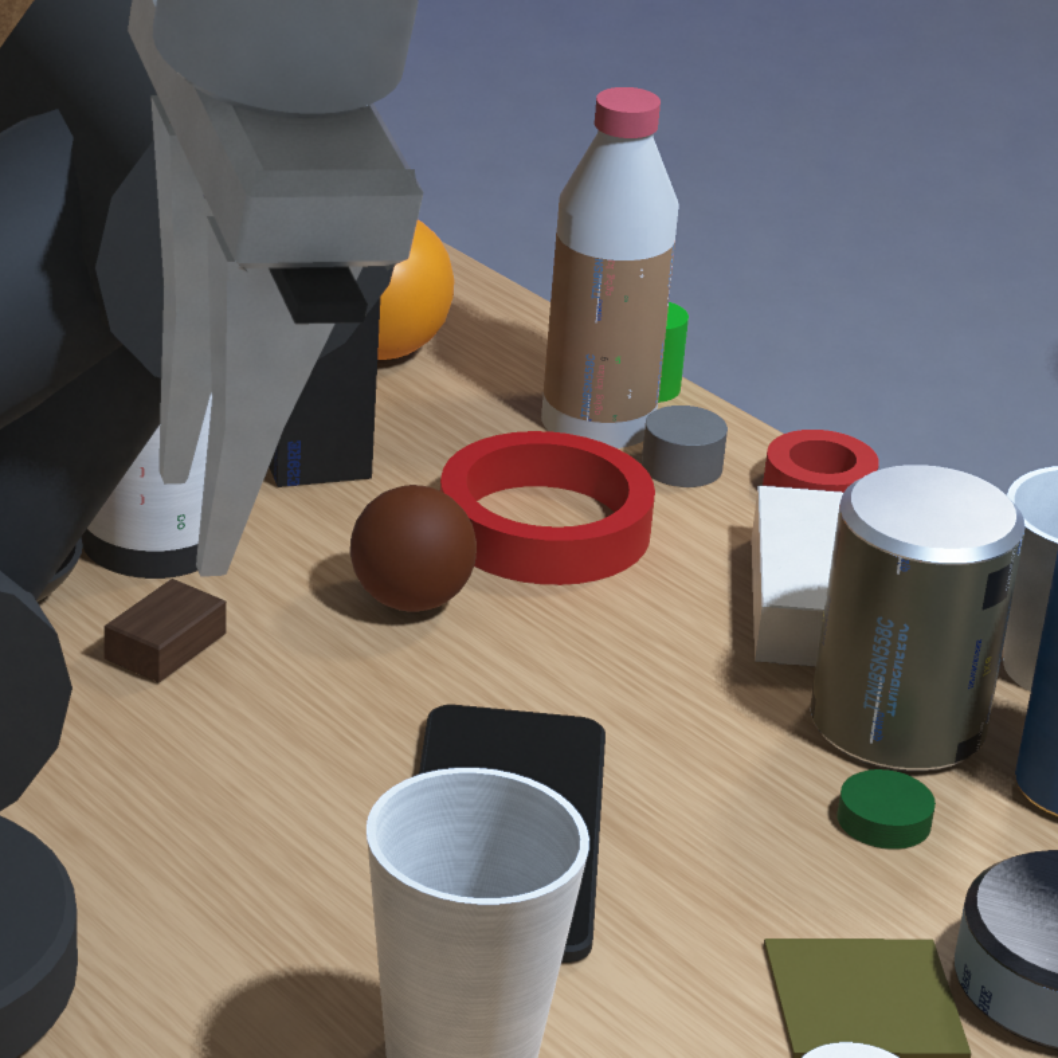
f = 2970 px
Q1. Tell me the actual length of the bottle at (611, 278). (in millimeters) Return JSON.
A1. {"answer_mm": 175}

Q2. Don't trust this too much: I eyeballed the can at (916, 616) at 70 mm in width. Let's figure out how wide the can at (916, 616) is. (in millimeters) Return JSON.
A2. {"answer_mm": 73}

